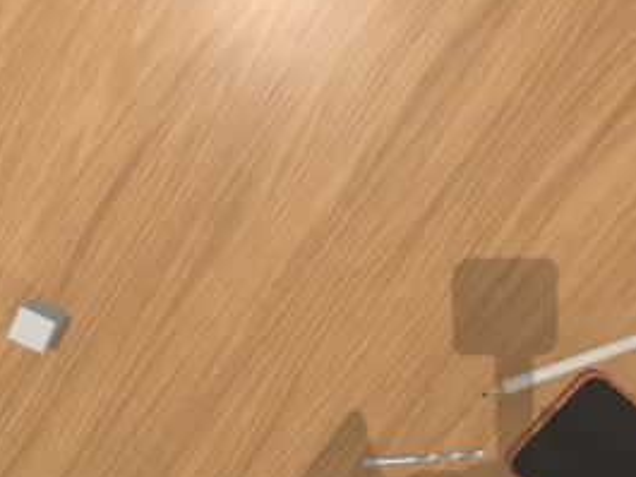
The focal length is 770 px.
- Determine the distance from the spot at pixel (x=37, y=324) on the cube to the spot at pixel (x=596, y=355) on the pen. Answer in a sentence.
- Going straight from the spot at pixel (x=37, y=324) on the cube to the spot at pixel (x=596, y=355) on the pen covers 10.7 inches.
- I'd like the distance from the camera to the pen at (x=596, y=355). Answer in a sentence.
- In camera coordinates, the pen at (x=596, y=355) has a depth of 14.6 inches.
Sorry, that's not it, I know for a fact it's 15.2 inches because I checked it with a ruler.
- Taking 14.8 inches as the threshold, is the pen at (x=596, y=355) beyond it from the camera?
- yes
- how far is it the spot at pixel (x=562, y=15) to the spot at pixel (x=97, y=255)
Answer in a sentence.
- A string stretched from the spot at pixel (x=562, y=15) to the spot at pixel (x=97, y=255) would measure 10.1 inches.
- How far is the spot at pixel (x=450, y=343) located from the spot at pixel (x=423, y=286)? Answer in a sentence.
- The straight-line distance between the spot at pixel (x=450, y=343) and the spot at pixel (x=423, y=286) is 1.4 inches.
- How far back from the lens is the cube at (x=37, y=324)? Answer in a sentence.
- The cube at (x=37, y=324) has a depth from the camera of 15.4 inches.
